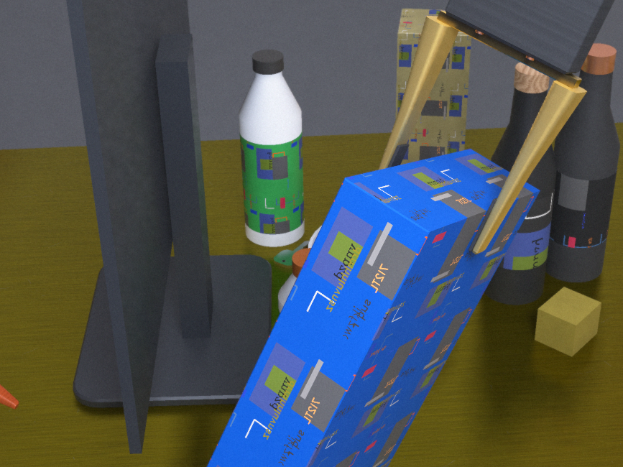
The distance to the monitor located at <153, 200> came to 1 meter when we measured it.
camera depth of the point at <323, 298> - 0.73 meters
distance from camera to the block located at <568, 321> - 1.154 meters
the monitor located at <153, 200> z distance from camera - 1 meter
